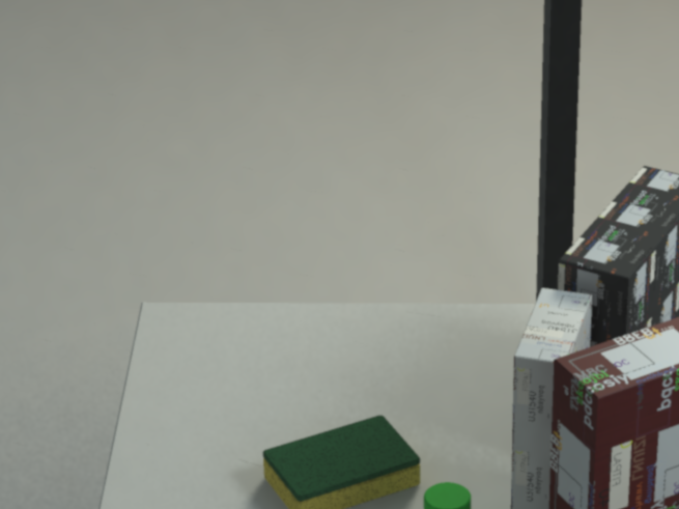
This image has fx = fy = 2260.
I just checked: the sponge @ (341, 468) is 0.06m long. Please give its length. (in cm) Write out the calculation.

Real size = 6.0 cm (given)
No estimate is needed, so the answer is 6.0 cm.
